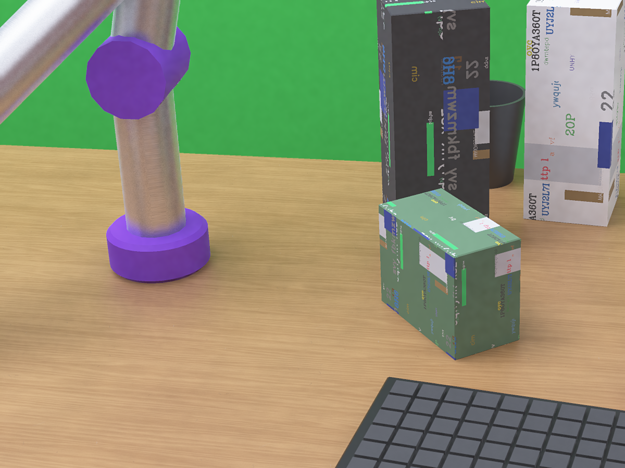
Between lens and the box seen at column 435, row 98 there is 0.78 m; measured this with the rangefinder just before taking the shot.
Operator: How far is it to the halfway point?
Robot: 0.39 m
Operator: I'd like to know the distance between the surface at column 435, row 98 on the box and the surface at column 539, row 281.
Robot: 0.12 m
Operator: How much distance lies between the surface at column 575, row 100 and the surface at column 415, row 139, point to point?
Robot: 0.11 m
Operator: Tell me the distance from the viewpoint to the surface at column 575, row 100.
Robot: 0.83 m
